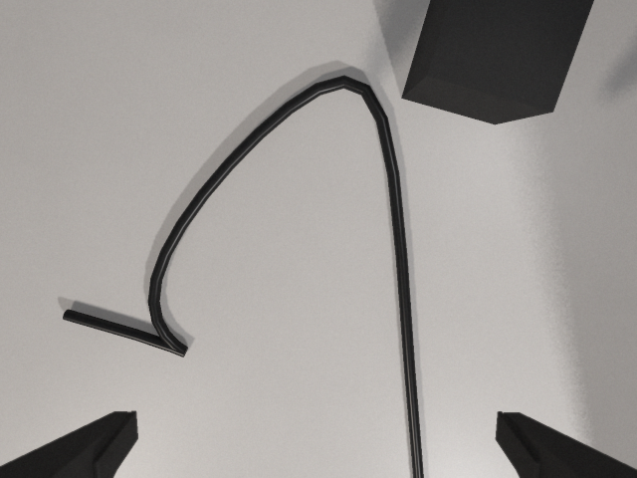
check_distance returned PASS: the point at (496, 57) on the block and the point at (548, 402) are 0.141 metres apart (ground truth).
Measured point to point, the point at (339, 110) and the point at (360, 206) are 0.037 metres apart.
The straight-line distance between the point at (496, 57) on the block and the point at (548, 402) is 0.141 metres.
